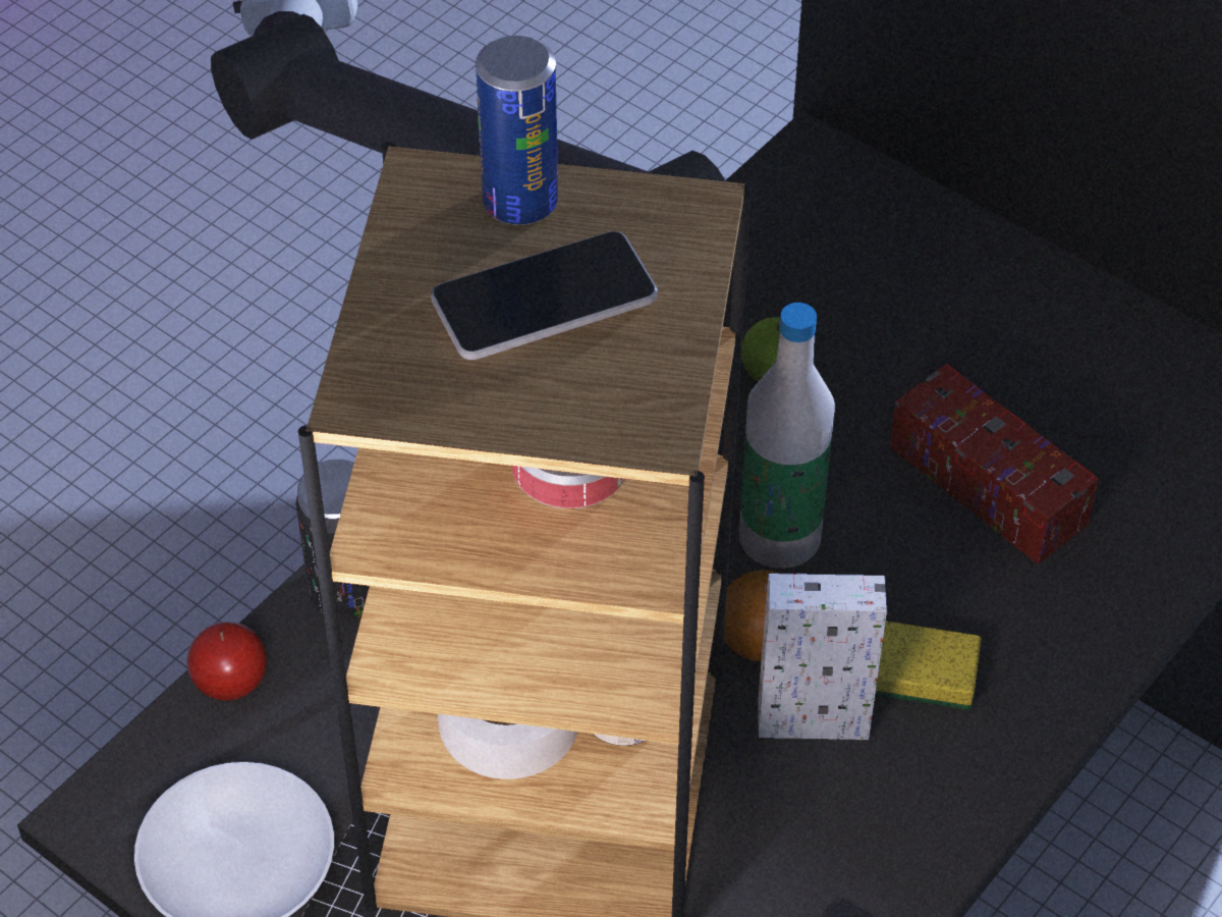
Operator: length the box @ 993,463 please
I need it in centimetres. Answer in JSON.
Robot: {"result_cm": 20}
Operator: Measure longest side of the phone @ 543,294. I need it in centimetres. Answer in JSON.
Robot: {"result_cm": 14}
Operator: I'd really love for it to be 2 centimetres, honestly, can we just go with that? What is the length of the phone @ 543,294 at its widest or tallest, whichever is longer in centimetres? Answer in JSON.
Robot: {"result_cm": 14}
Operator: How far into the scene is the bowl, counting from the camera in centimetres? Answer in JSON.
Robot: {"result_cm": 220}
